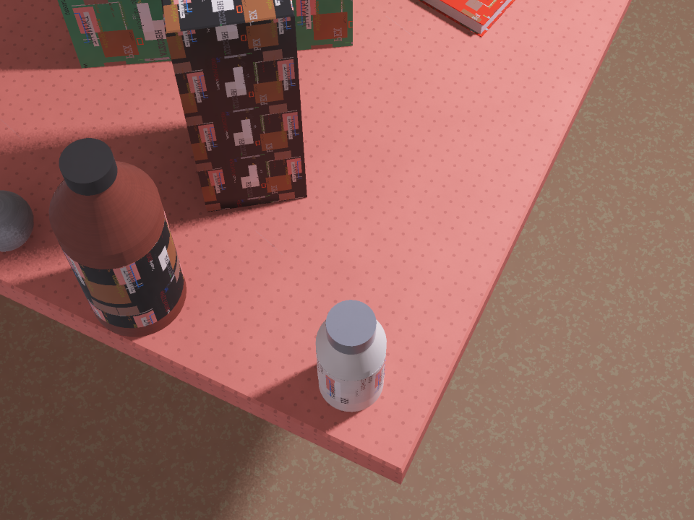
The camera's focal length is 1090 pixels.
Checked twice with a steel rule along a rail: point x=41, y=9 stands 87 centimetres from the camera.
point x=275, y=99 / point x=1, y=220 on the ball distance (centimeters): 21
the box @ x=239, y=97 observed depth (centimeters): 67
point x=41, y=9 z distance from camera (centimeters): 87
